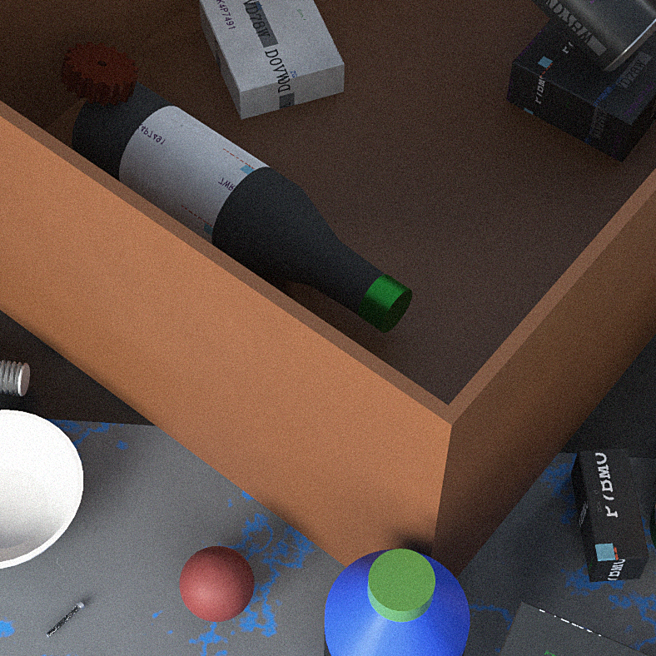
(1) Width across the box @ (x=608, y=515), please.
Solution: 33 mm
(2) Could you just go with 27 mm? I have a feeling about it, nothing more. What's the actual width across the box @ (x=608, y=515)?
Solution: 33 mm
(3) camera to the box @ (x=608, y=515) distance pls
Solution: 827 mm
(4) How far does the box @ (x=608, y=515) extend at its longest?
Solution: 71 mm
